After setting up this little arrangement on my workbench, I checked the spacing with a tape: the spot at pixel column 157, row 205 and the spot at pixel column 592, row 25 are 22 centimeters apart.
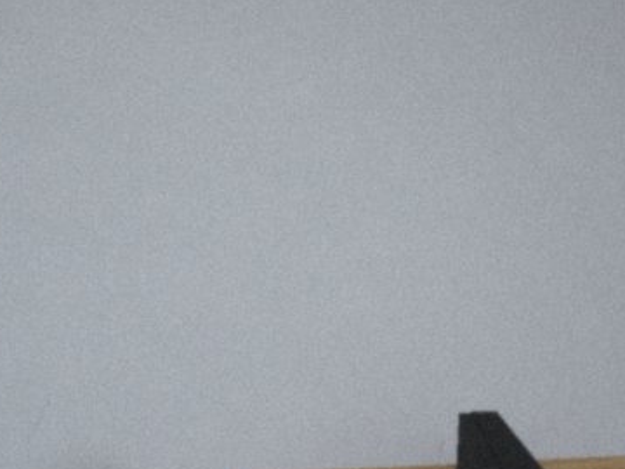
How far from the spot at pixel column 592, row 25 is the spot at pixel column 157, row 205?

Using the given value, 22 centimeters.

